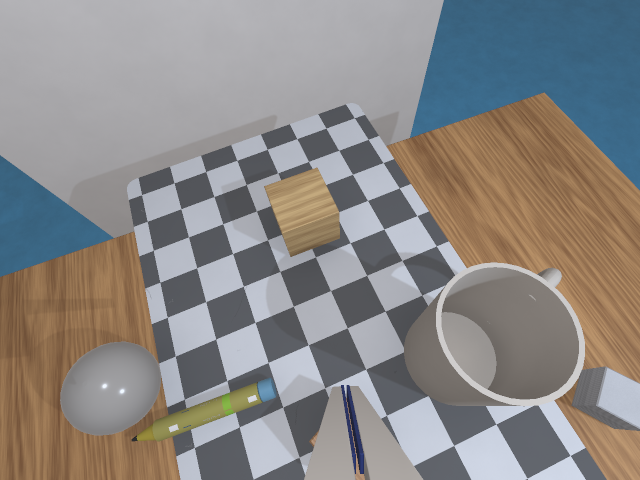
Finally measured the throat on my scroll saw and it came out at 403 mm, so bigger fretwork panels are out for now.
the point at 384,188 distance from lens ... 369 mm.
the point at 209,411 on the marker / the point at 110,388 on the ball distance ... 74 mm.
